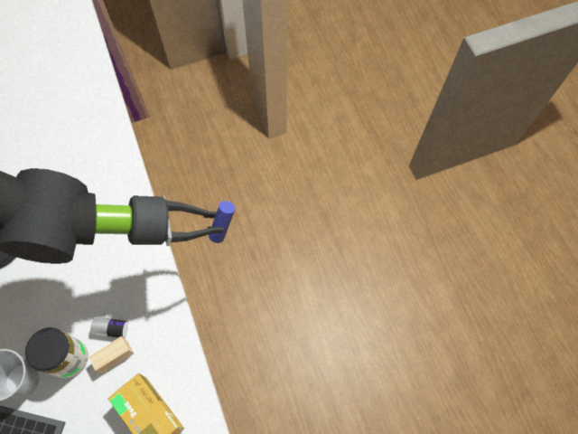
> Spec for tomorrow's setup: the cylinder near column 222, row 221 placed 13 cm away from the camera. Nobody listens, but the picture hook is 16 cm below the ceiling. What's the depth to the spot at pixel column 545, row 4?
257.1 cm.
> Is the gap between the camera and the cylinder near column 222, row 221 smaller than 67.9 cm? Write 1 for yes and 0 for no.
0
